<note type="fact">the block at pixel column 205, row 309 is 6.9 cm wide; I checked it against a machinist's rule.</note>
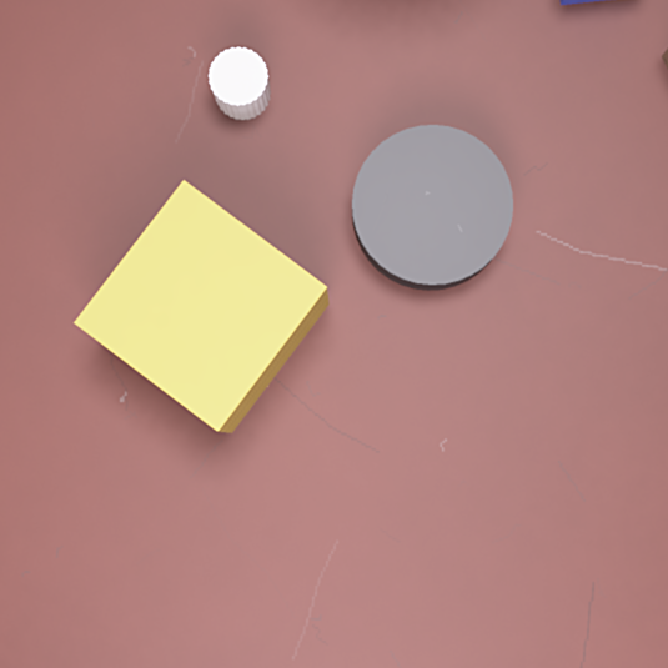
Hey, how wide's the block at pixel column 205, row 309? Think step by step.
Physical size = 6.9 cm (given)
No estimate is needed, so the answer is 6.9 cm.
